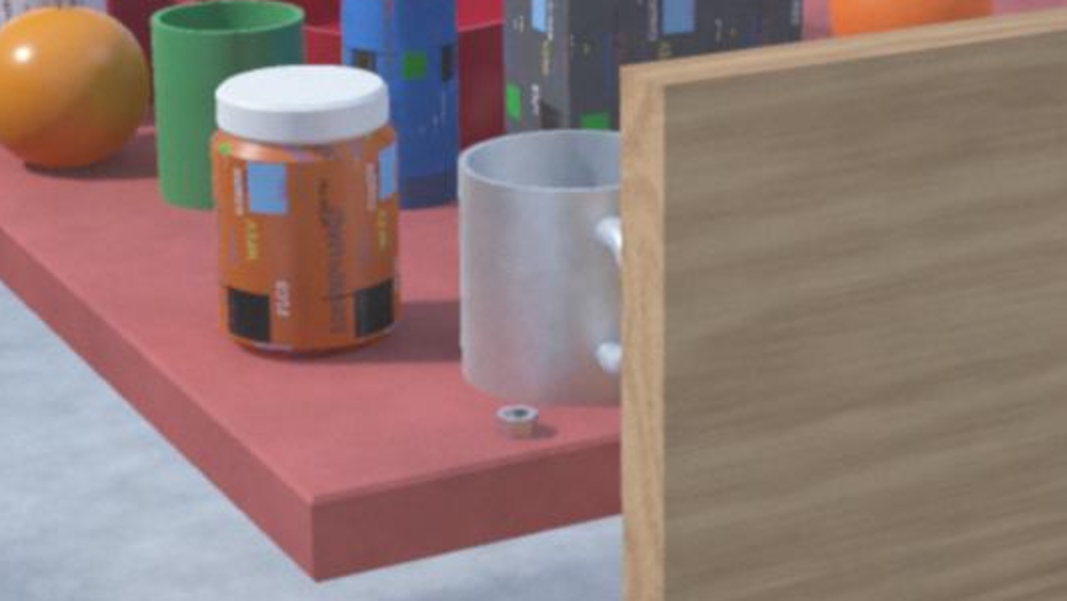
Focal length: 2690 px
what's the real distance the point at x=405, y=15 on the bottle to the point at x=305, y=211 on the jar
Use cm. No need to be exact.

20 cm

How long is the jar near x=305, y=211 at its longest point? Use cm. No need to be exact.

11 cm

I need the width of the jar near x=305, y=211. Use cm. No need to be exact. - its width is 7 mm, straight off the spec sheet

7 mm can't be right. It looks like about 7 cm.

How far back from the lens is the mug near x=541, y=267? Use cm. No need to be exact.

93 cm

